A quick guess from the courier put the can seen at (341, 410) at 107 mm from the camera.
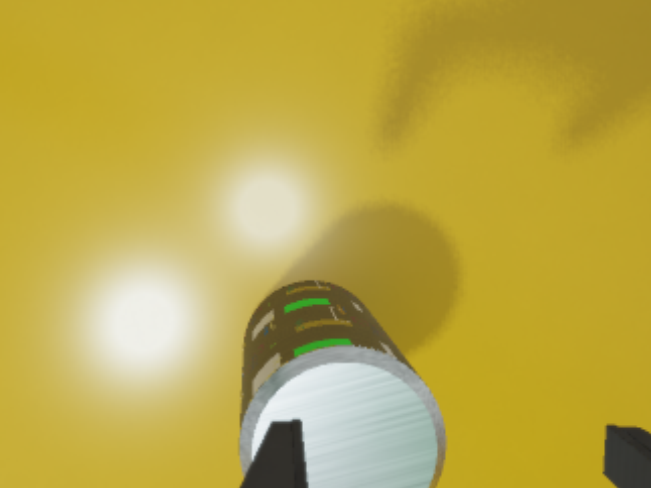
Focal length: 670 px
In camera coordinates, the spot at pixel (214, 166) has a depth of 318 mm.
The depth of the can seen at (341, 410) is 212 mm.
